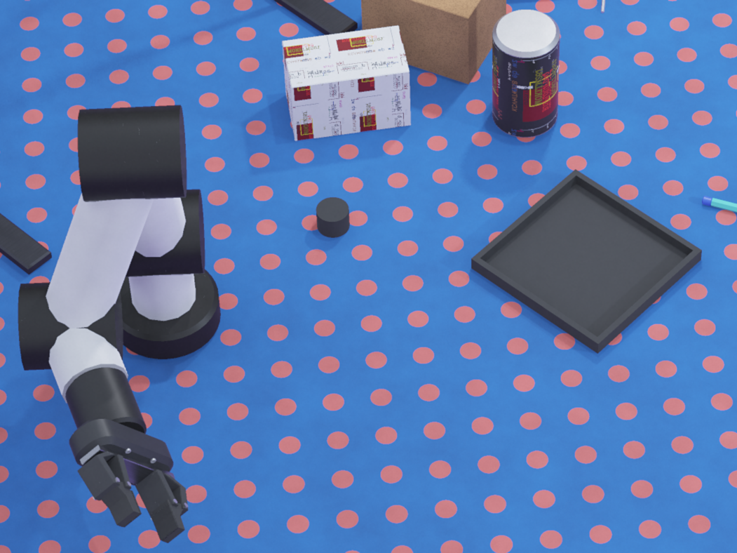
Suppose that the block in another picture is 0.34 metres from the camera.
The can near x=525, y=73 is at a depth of 2.86 metres.
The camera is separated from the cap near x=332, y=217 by 2.85 metres.
